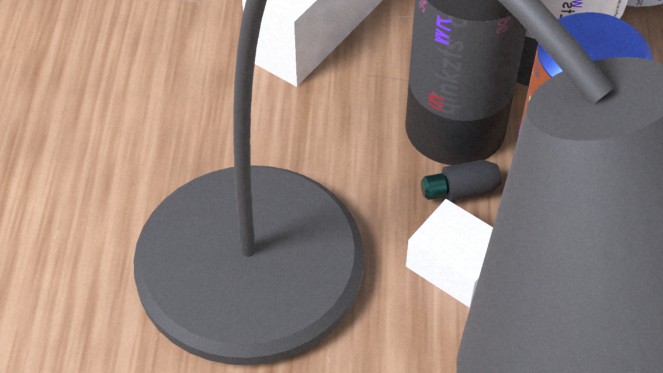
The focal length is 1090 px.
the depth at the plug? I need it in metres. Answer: around 0.603 m
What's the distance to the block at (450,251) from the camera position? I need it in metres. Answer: around 0.568 m
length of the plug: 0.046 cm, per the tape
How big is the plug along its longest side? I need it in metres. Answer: That 0.046 cm doesn't fit this picture. I'd estimate 0.046 m.
